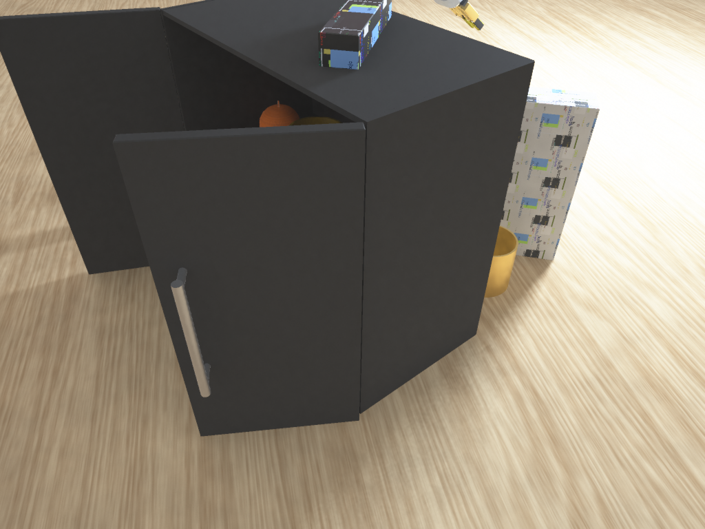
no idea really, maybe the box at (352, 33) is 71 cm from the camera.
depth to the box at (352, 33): 54 cm
